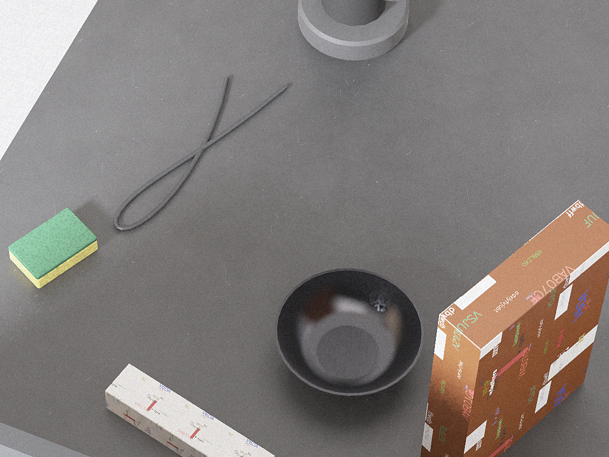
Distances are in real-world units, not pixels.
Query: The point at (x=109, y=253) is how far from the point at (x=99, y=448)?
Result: 0.25 metres
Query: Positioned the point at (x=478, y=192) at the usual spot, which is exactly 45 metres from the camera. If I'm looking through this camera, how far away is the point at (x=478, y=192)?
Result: I think there's been a mix-up: it looks like 2.66 metres, not 45 metres.
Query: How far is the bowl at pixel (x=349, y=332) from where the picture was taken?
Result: 2.54 metres
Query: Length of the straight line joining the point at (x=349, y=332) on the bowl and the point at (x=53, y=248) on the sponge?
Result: 0.35 metres
